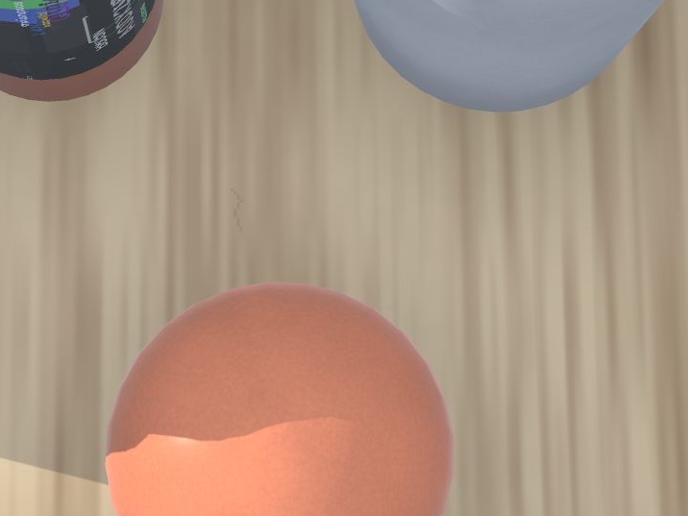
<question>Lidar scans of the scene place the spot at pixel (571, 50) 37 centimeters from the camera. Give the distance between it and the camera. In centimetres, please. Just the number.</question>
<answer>37</answer>
